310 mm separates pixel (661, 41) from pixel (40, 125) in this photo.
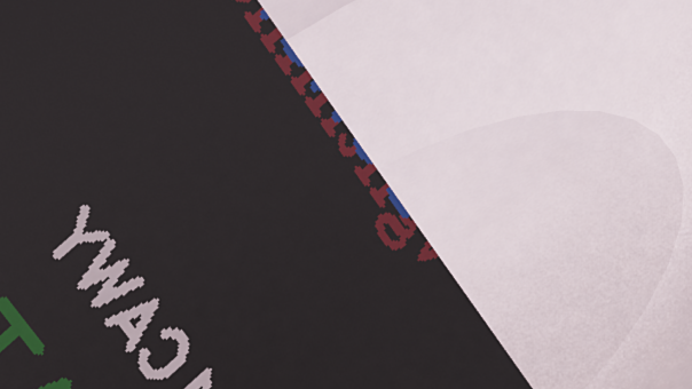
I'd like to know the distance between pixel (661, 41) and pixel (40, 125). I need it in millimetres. 310 mm
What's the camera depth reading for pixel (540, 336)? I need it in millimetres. 580 mm
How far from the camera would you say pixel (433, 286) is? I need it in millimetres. 349 mm
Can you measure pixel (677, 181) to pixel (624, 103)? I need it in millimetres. 35 mm
